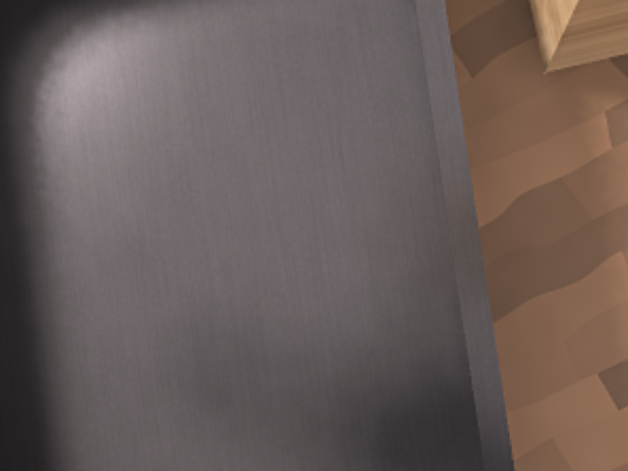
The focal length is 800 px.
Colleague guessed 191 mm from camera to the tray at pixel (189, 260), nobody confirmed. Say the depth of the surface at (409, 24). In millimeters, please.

169 mm

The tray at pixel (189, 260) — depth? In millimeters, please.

178 mm

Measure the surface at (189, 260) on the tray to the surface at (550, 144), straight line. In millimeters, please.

81 mm

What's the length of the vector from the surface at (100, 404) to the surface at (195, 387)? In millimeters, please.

24 mm

